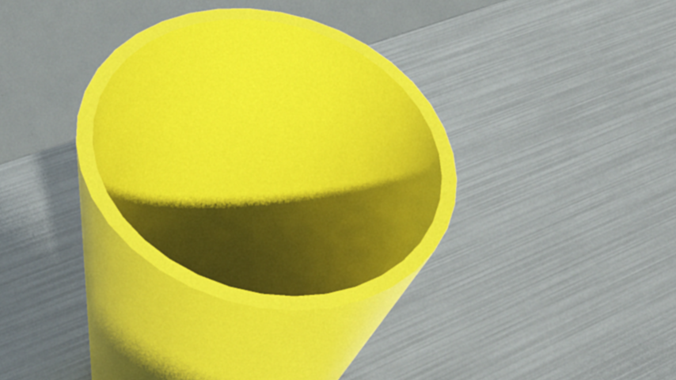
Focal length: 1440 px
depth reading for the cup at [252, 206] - 33.8 cm
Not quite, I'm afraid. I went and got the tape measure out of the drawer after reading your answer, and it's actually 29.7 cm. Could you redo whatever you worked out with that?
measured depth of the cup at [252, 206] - 29.7 cm
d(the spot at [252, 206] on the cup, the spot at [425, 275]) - 5.9 cm
